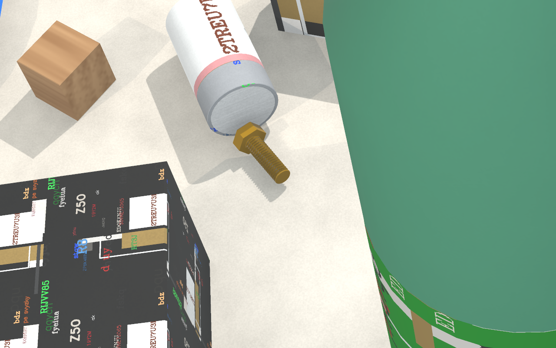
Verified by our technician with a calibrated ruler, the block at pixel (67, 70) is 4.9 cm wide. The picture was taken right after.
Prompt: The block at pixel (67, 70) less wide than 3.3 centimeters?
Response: Nope

